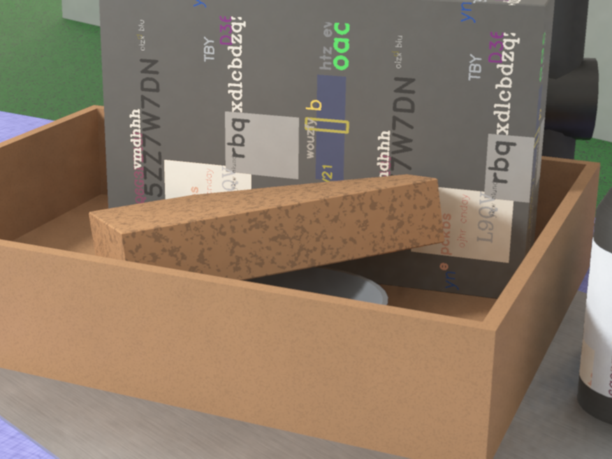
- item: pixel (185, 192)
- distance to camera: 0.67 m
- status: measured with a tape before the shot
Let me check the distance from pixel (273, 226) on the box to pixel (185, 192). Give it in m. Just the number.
0.117
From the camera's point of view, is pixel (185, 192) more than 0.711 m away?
nope
